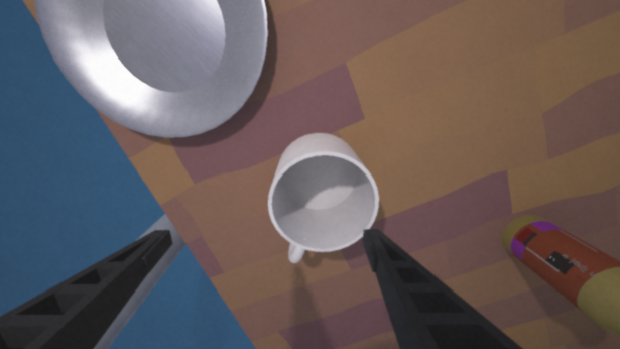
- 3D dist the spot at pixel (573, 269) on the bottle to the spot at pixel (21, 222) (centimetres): 187.3
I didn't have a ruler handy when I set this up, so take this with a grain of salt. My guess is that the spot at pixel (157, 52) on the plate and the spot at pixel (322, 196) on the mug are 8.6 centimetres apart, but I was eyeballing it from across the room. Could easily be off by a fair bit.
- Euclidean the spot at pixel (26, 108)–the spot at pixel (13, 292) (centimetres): 102.6
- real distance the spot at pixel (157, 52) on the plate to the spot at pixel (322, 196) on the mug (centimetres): 21.5
